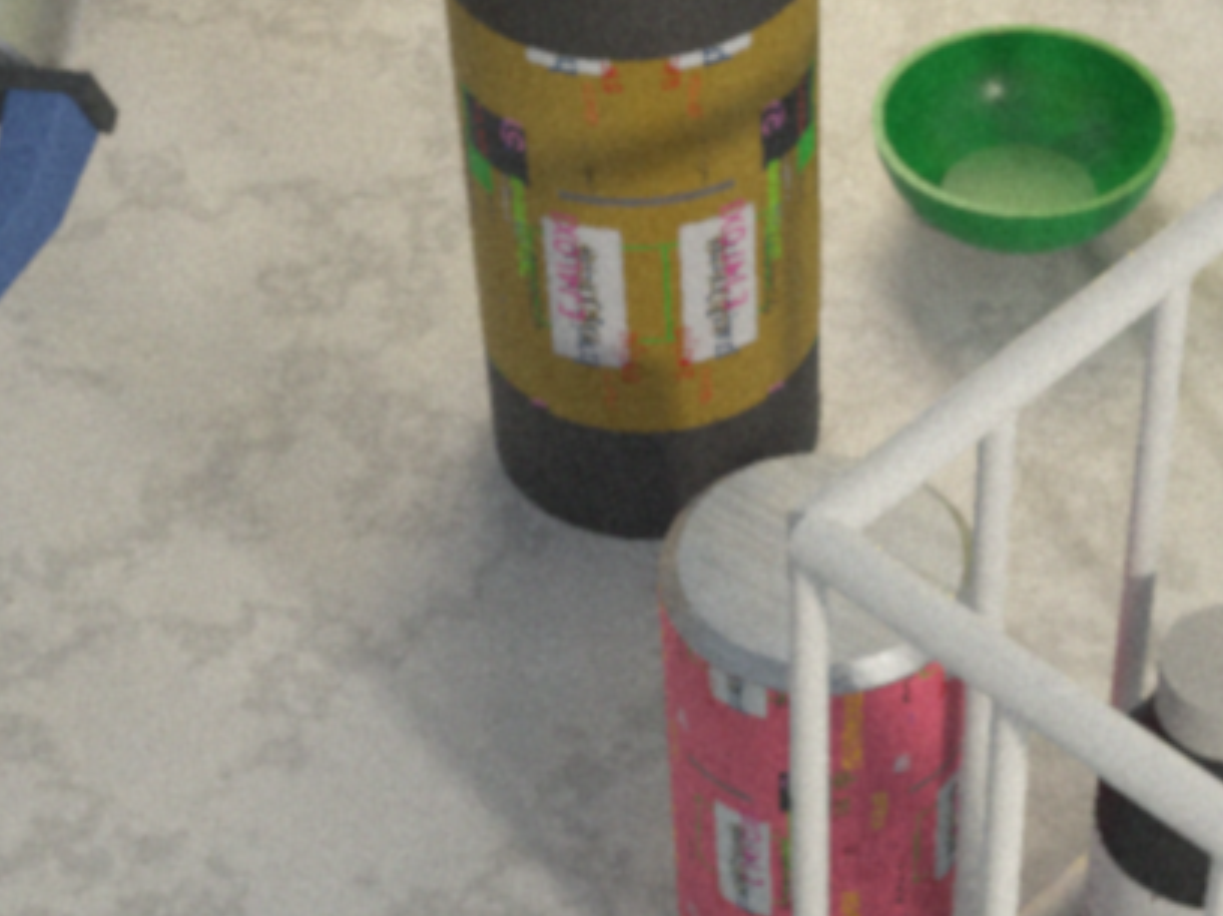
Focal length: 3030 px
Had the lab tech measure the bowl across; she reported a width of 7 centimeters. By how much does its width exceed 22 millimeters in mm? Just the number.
48
